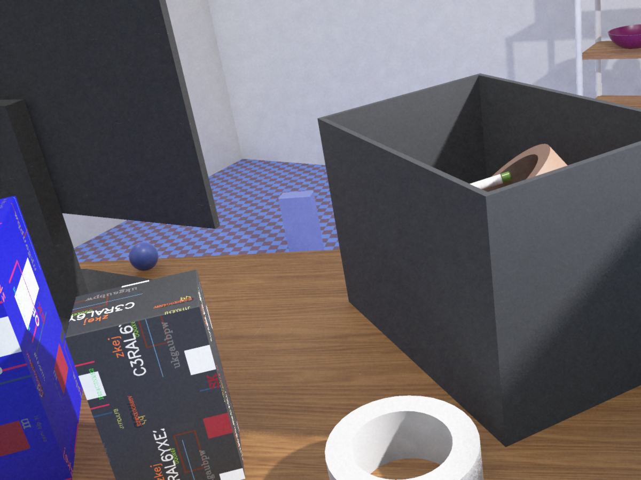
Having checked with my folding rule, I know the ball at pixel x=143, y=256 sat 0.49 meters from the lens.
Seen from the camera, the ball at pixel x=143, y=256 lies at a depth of 0.49 meters.
